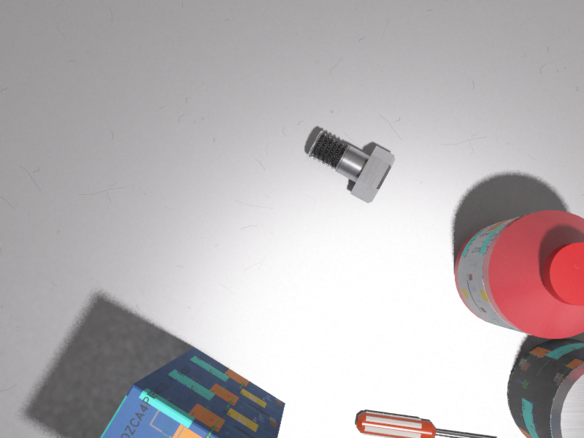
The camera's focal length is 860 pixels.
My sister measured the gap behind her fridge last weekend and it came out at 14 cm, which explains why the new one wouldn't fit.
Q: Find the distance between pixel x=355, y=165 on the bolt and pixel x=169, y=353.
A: 17.5 cm
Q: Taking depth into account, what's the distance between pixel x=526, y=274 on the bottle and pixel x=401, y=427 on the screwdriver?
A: 16.4 cm
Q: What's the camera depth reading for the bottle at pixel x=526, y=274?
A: 43.5 cm
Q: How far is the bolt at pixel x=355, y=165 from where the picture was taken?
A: 55.1 cm
